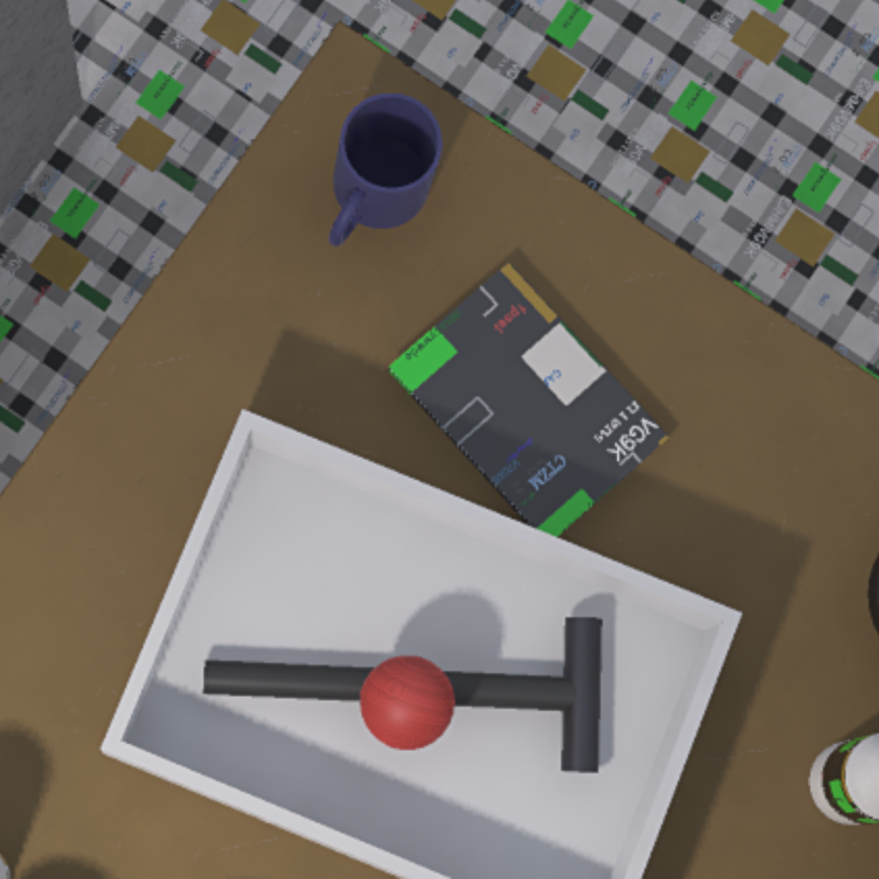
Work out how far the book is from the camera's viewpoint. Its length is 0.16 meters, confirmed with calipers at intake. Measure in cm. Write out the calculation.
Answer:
Physical span ≈ 16.0 cm (from the question)
Edges: (450, 317), (607, 491)
Span in pixels = √((607 - 450)² + (491 - 317)²) = 234 px
Focal length ≈ 2830 px
Distance = focal length · physical span / span in pixels = 2830 · 16.0 / 234 = 193.5 cm
